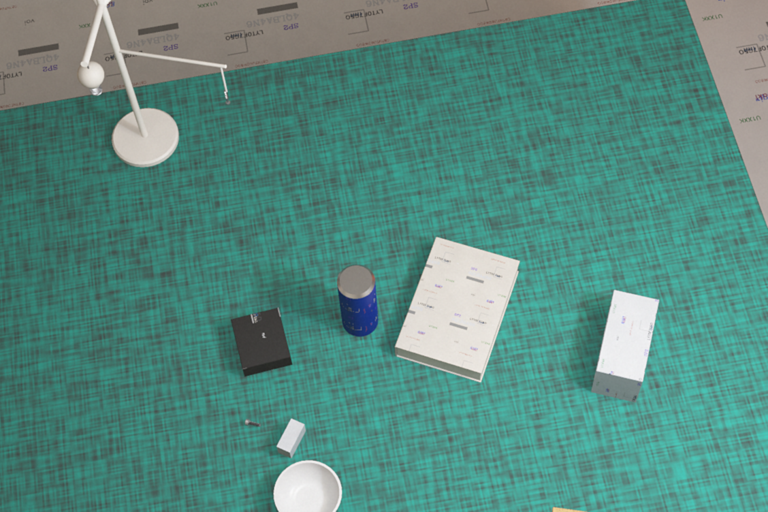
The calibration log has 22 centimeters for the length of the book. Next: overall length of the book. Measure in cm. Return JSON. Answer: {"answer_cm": 22}
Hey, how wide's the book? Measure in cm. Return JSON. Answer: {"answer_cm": 15}
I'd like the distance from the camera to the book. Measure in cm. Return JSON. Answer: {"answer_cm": 236}
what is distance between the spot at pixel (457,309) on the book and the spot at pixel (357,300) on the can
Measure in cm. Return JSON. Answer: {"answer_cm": 19}
